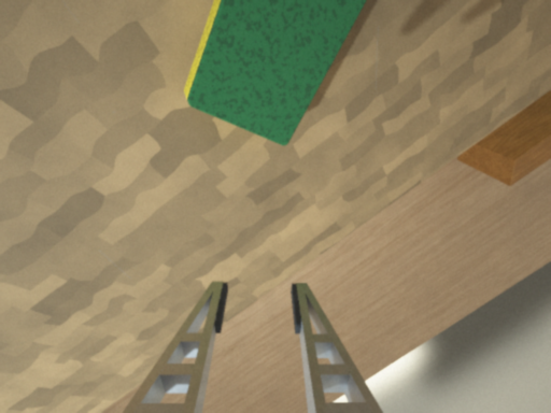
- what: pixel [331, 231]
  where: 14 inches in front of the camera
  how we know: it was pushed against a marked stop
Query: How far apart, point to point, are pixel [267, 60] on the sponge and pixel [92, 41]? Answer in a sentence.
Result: I get 4.3 inches.
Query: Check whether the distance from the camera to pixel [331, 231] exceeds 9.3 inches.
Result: Yes
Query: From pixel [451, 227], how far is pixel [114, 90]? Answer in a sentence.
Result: I get 98.2 inches.
